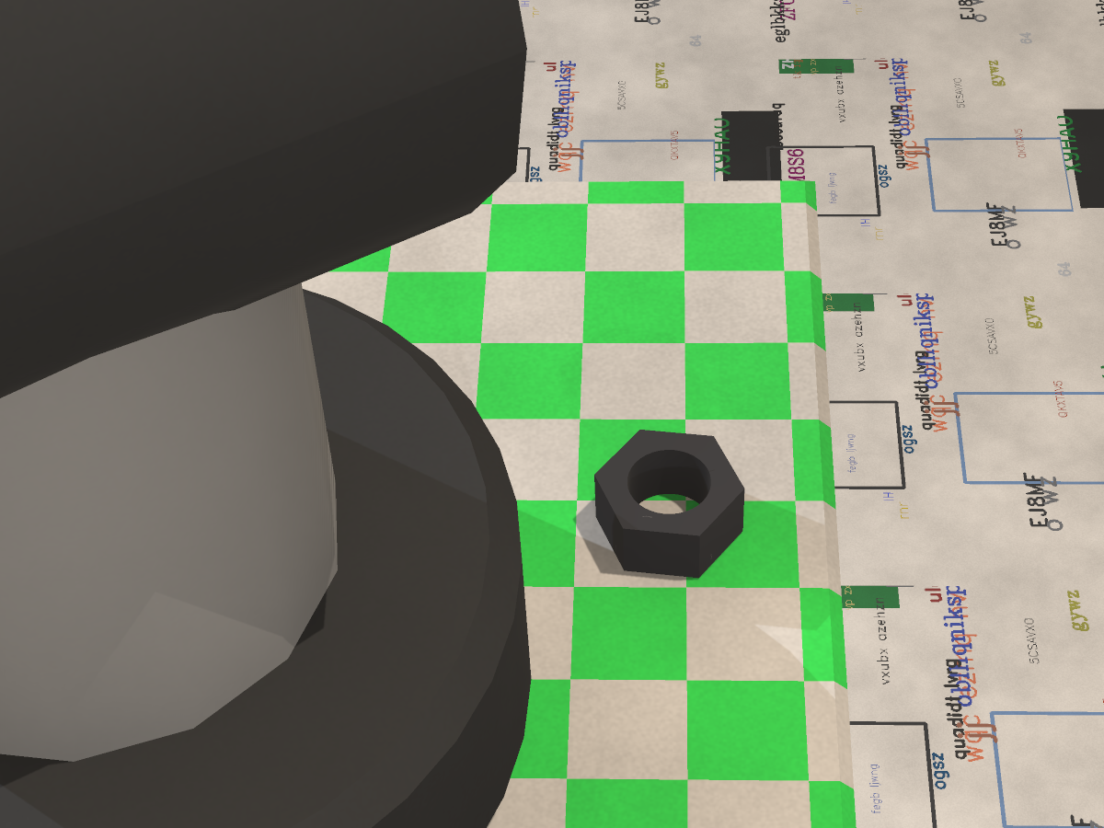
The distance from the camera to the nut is 0.337 m.
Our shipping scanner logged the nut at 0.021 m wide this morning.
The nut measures 0.021 m across.
